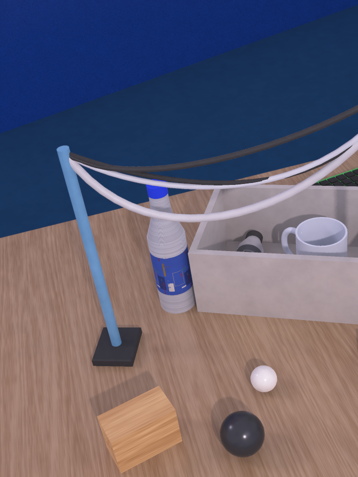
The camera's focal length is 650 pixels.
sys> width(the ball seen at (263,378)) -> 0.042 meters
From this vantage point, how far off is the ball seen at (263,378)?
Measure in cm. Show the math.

Physical span = 4.2 cm (from the question)
Edge pixels: (251, 378), (276, 378)
Apparent span = 276 − 251 = 25 px
Distance from the camera = focal length × physical span / apparent span = 650 × 4.2 / 25 = 109.2 cm
